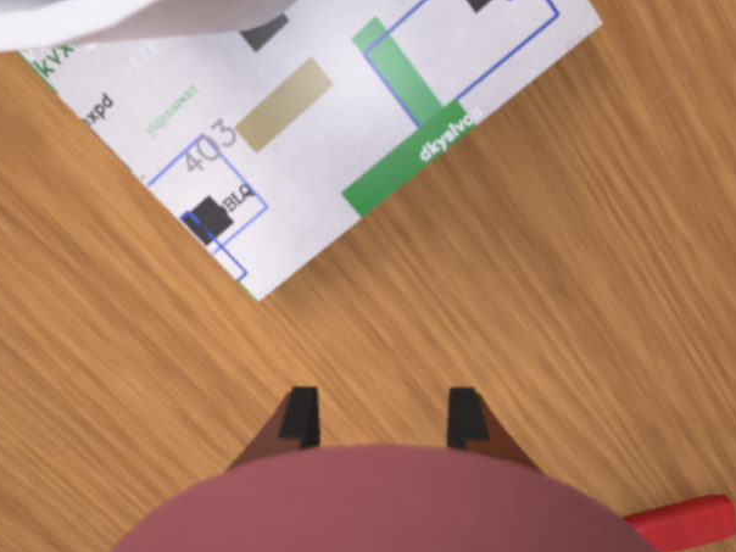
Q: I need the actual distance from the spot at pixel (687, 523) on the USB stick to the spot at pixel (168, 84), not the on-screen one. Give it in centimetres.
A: 22.3
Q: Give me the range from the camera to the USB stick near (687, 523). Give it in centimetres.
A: 18.4
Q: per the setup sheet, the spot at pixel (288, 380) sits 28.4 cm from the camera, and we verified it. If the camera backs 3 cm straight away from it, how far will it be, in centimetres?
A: 31.4
